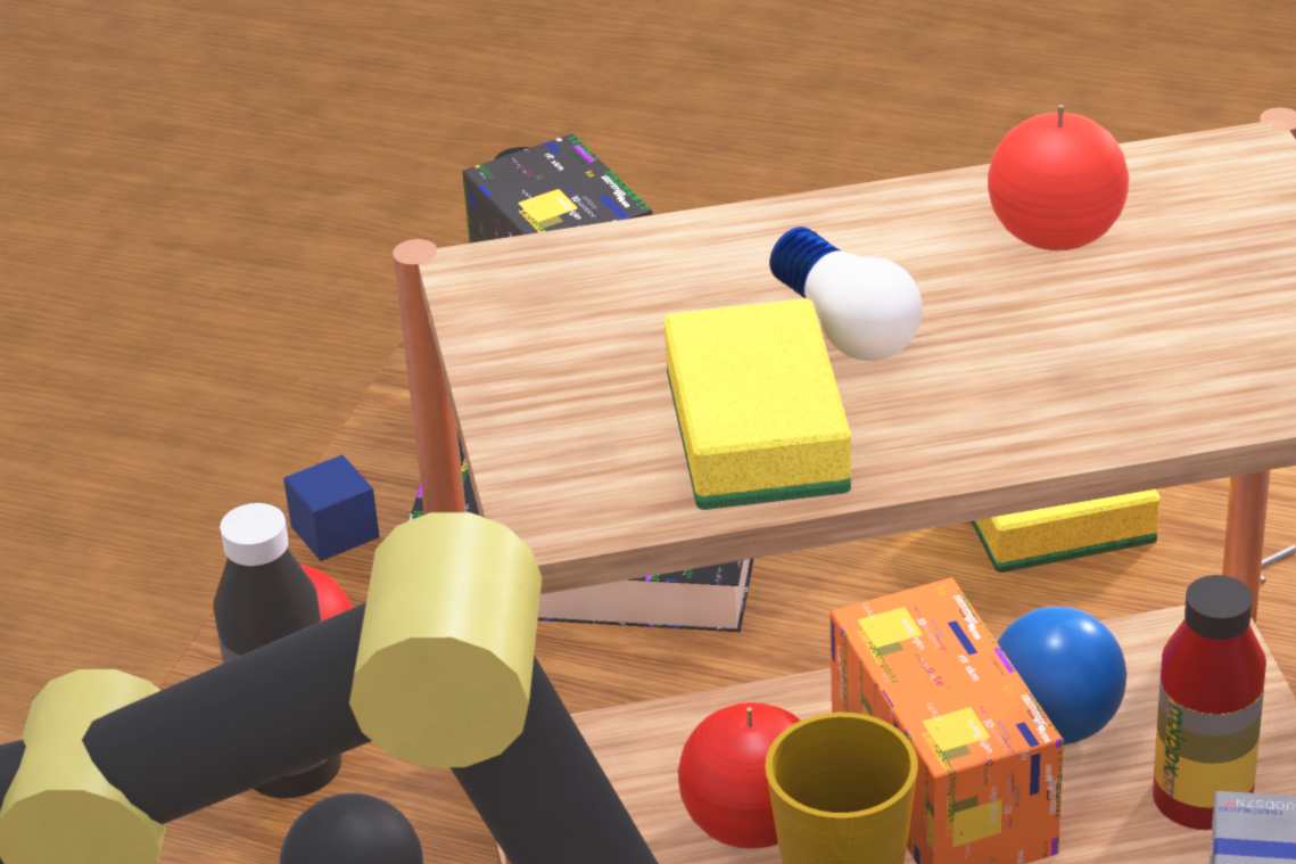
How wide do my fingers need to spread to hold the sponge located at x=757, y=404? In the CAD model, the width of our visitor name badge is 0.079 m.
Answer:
~0.06 m
